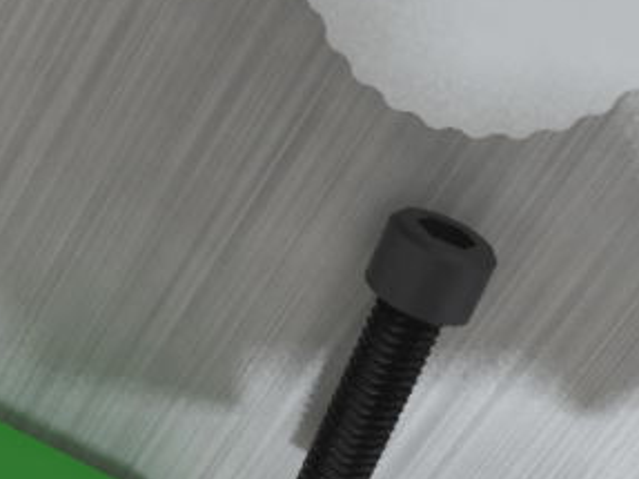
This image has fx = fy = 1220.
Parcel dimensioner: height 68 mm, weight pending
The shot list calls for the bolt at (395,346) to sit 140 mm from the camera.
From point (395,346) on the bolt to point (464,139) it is 35 mm.
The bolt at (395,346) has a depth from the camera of 194 mm.
